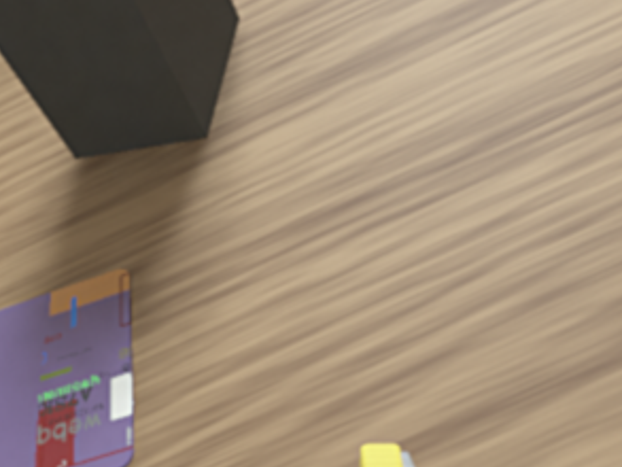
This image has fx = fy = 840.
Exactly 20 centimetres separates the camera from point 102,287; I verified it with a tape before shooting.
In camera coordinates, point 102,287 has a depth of 20 centimetres.
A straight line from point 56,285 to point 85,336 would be 2 centimetres long.
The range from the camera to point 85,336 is 19 centimetres.
